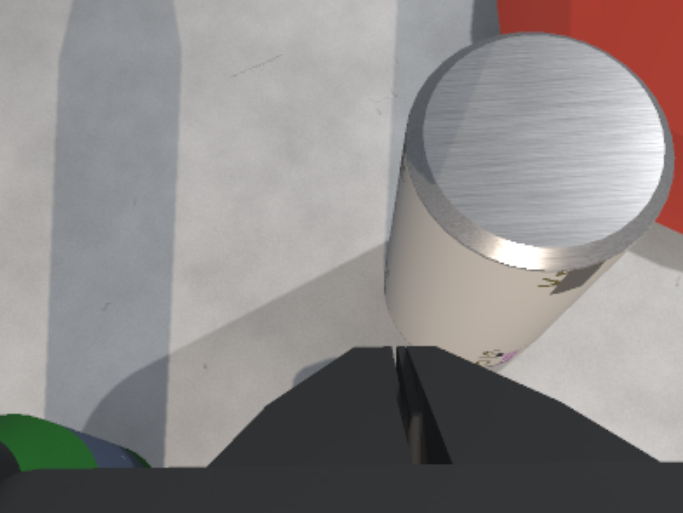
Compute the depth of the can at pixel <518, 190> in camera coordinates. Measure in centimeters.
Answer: 17.6 centimetres
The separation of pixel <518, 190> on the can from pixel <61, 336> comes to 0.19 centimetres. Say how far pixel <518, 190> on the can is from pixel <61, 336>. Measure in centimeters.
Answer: 0.19 centimetres can't be right. It looks like about 19.6 centimetres.
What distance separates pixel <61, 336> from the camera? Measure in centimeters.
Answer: 29 centimetres
